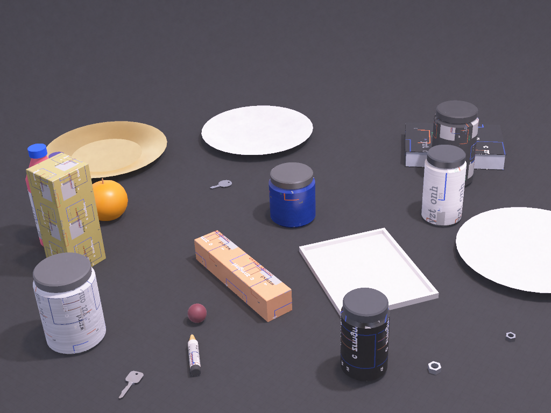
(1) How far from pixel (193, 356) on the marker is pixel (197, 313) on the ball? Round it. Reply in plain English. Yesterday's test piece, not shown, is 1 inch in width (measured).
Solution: A straight line from pixel (197, 313) on the ball to pixel (193, 356) on the marker would be 3 inches long.
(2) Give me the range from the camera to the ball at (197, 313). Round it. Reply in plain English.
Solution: In camera coordinates, the ball at (197, 313) has a depth of 47 inches.
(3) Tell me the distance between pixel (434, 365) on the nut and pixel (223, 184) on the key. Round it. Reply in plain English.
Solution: Measured in 3D, the distance from pixel (434, 365) on the nut to pixel (223, 184) on the key is 24 inches.
